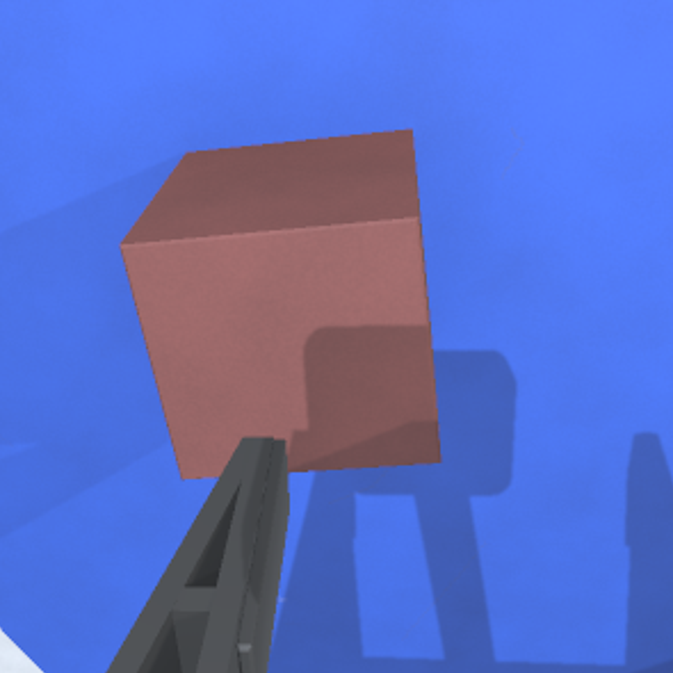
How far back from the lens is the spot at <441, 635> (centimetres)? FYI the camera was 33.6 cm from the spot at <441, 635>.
33.6 cm
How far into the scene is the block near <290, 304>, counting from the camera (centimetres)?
18.7 cm
